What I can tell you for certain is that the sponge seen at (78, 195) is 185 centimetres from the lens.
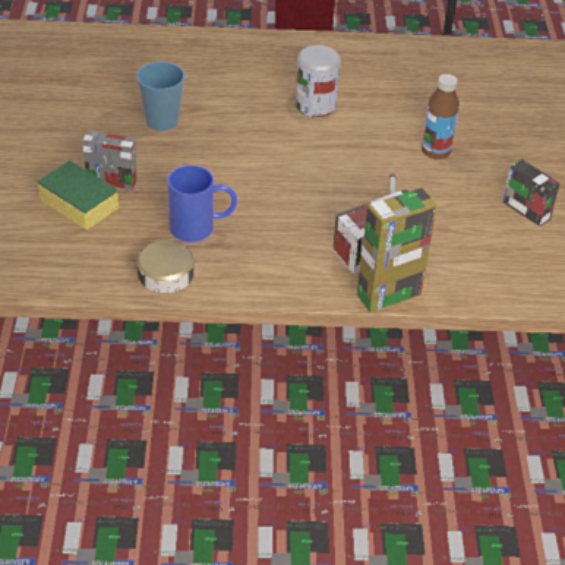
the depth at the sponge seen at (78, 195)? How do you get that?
Depth ≈ 185.0 cm (given)
Answer: 185.0 cm
